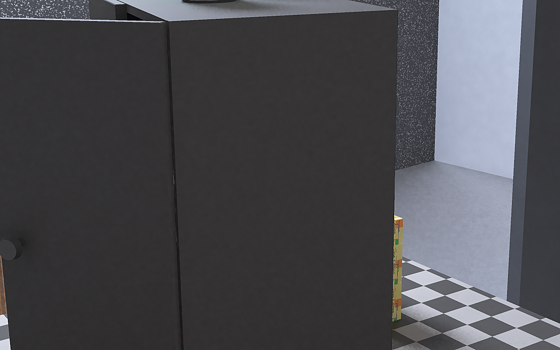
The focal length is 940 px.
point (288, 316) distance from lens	107.6 cm
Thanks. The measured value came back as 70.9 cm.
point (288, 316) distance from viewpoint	70.9 cm
